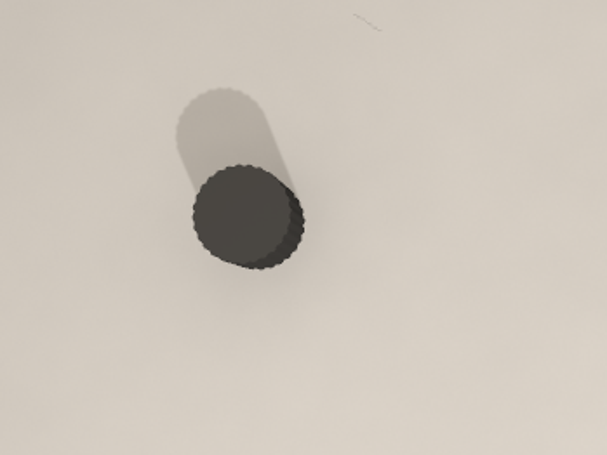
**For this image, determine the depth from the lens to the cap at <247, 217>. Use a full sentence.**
The camera sees the cap at <247, 217> at a depth of 0.23 metres.

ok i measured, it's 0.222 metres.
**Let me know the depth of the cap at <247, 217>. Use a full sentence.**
The range from the camera to the cap at <247, 217> is 0.222 metres.

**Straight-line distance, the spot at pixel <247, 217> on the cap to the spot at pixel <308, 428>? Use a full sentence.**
Measured in 3D, the distance from the spot at pixel <247, 217> on the cap to the spot at pixel <308, 428> is 0.054 metres.

